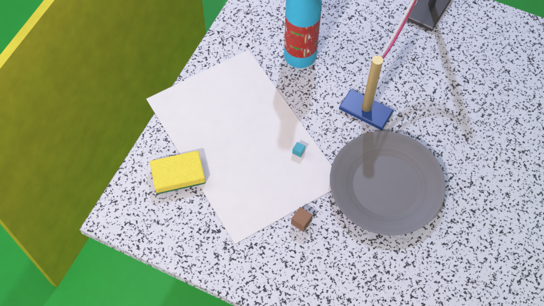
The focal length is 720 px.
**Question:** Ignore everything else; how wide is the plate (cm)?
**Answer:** Approximately 24 cm

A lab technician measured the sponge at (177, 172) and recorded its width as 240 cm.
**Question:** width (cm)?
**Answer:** That 240 cm doesn't fit this picture. I'd estimate 7 cm.

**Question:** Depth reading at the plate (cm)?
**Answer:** Approximately 150 cm

